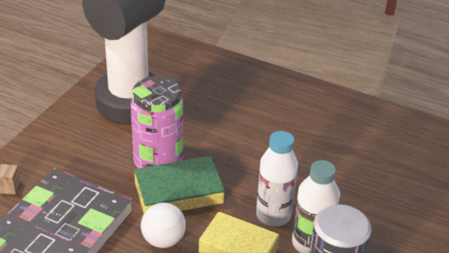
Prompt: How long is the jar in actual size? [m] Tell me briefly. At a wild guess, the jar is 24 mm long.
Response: 0.123 m end to end.

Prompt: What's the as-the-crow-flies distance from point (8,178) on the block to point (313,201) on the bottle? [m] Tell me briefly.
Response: It's about 0.415 m.

